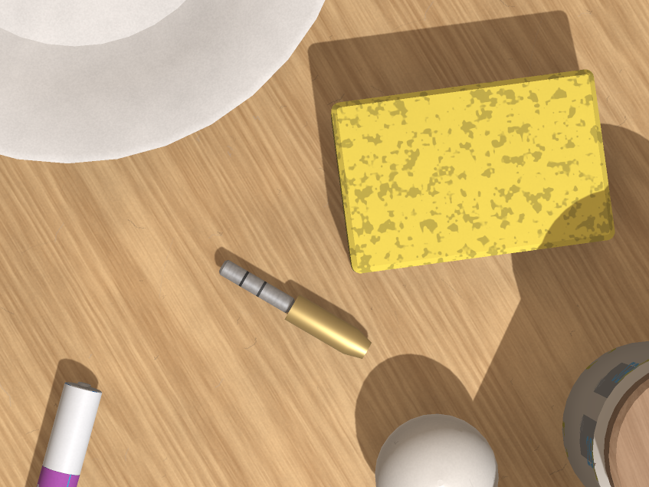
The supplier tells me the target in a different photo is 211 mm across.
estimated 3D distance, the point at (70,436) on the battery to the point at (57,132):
111 mm
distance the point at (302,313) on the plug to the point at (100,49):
123 mm
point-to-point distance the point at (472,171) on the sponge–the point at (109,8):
149 mm
